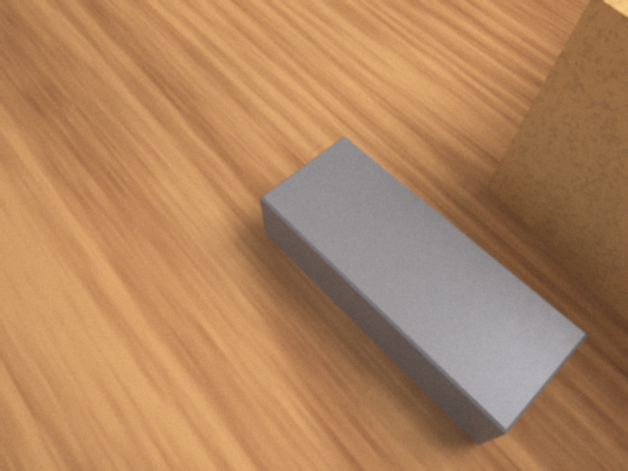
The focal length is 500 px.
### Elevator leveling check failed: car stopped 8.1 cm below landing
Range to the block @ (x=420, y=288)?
21.3 cm.

